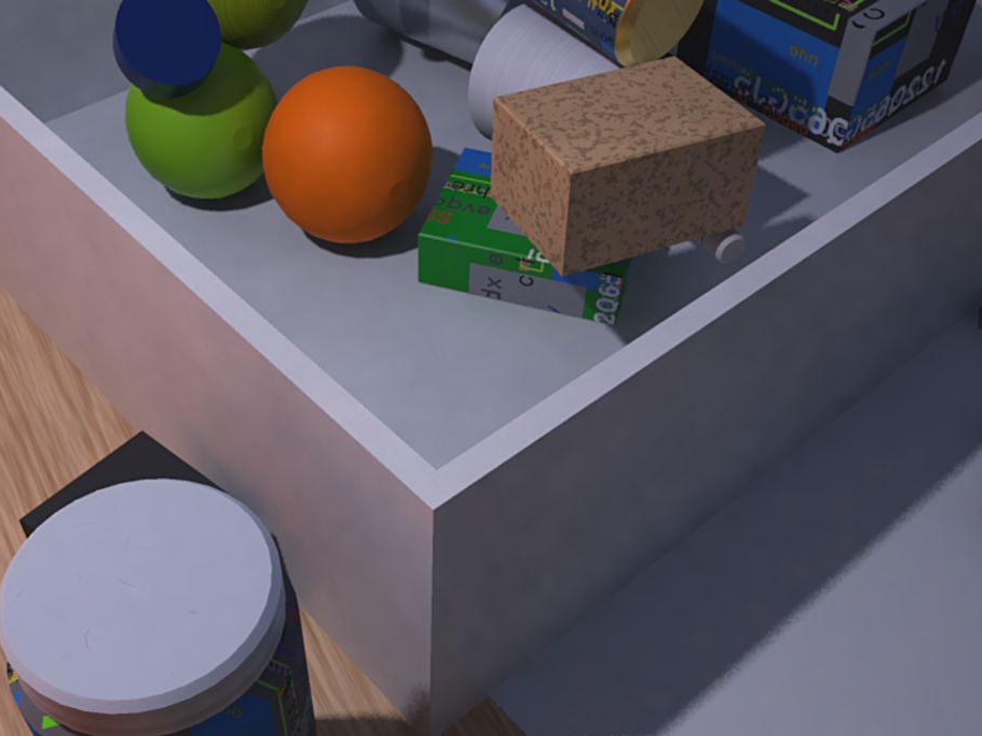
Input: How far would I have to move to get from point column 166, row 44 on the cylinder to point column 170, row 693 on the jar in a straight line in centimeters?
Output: 32.4 cm.
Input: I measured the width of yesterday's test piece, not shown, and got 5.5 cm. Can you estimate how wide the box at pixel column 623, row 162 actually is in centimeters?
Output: 6.7 cm.
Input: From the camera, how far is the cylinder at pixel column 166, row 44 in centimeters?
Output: 46.2 cm.
